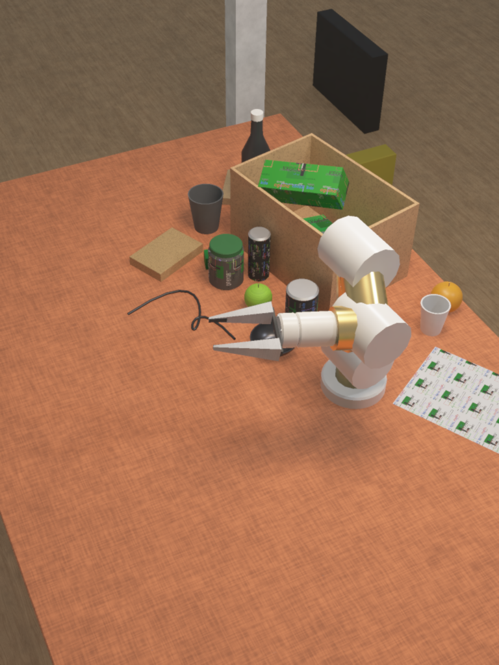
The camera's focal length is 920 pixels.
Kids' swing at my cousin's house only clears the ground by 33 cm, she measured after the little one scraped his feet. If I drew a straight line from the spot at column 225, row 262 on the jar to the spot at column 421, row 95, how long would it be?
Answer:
About 299 cm.
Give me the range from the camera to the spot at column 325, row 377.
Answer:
About 198 cm.
